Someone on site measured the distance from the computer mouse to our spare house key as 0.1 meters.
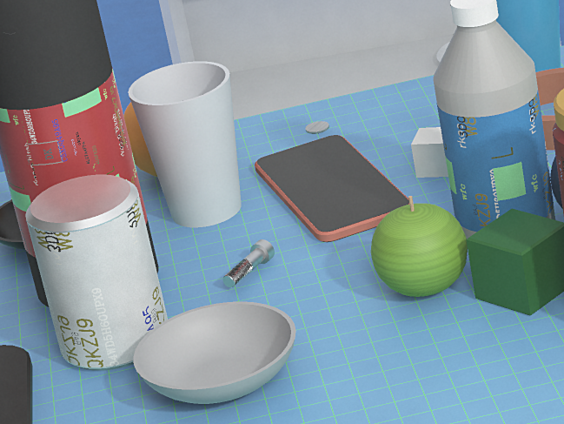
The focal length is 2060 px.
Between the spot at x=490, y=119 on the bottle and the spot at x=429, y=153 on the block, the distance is 0.16 meters.
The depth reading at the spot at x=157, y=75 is 1.51 meters.
